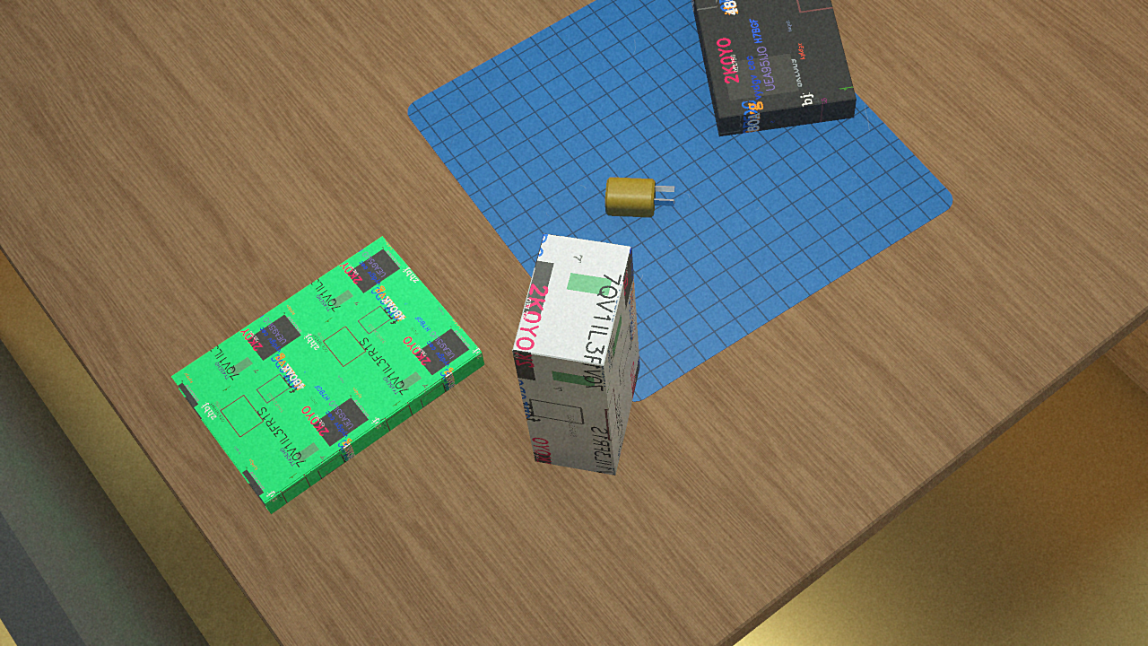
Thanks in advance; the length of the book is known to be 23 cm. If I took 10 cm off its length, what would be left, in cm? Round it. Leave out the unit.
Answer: 13
